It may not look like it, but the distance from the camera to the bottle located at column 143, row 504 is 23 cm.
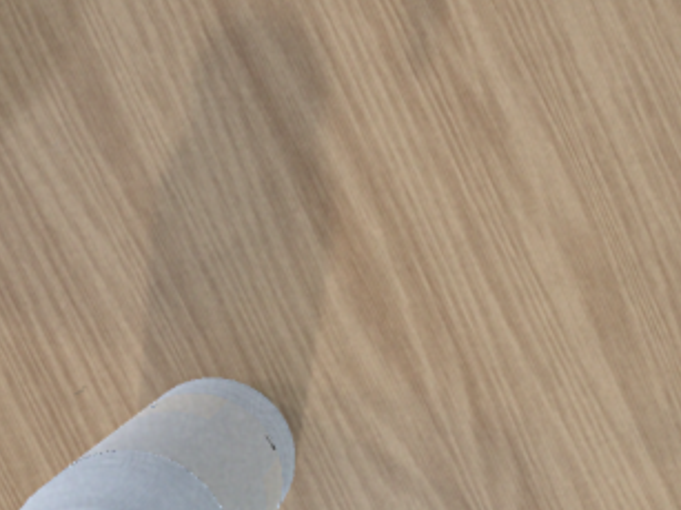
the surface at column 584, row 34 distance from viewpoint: 29 cm
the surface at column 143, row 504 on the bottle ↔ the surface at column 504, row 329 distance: 13 cm
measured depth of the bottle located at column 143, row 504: 23 cm
